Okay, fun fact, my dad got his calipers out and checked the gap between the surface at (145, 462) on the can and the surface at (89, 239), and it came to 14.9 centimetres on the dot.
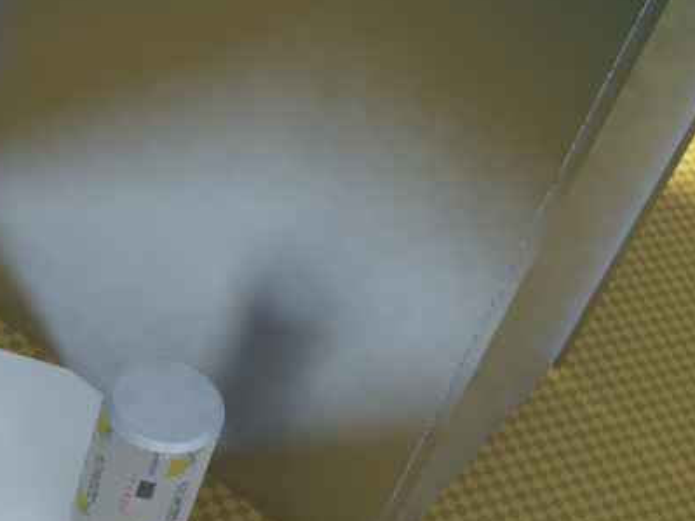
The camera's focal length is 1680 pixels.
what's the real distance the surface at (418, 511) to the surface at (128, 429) It comes to 21.5 centimetres.
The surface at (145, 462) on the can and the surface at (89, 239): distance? Straight line: 14.9 centimetres.
